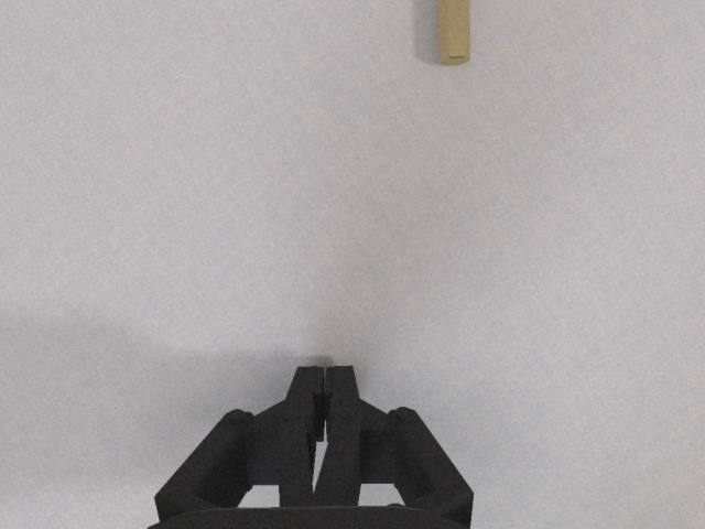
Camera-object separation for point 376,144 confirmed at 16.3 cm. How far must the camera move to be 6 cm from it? 10.3 cm
